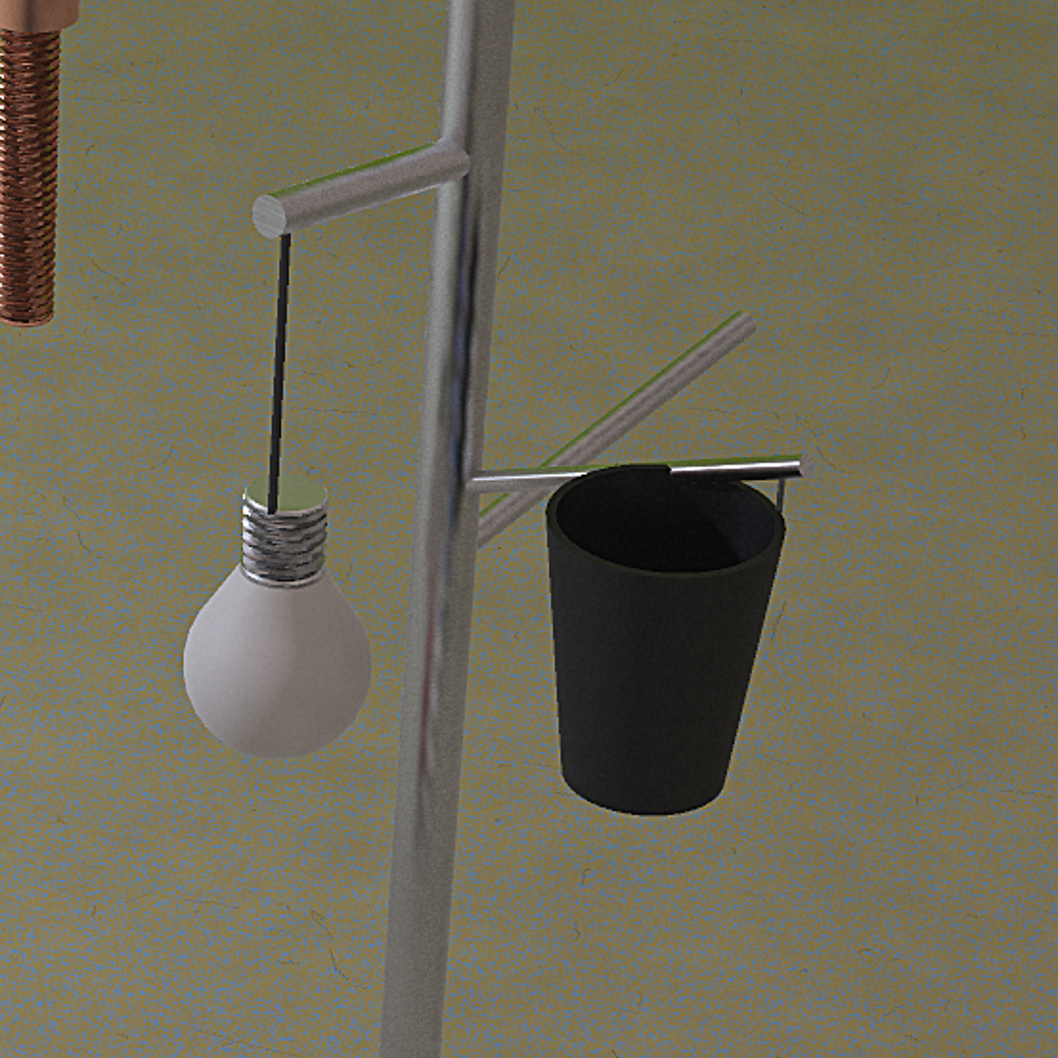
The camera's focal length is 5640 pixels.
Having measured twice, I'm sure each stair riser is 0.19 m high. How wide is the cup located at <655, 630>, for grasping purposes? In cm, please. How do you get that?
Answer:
Depth ≈ 164.1 cm
Edges: (552, 618), (752, 663)
Apparent size = √((752 - 552)² + (663 - 618)²) = 205 px
Actual size = depth · apparent size / focal length = 164.1 · 205 / 5640 = 6.0 cm
